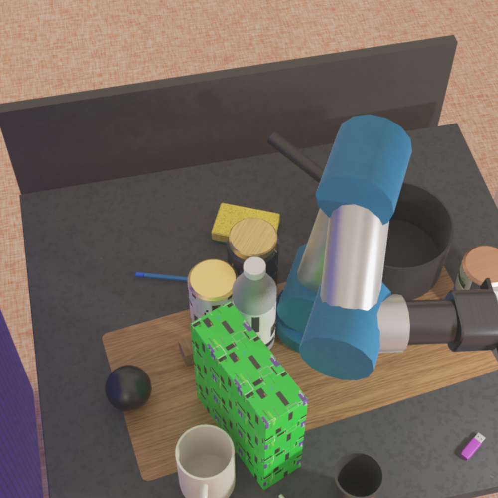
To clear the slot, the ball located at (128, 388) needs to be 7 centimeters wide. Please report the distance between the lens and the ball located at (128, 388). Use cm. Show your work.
True size ≈ 6.5 cm
Edge pixels: (105, 388), (151, 388)
Size in the image = 151 − 105 = 46 px
Focal length ≈ 940 px
Distance from the camera = focal length × true size ÷ size in the image = 940 × 6.5 ÷ 46 = 132.8 cm
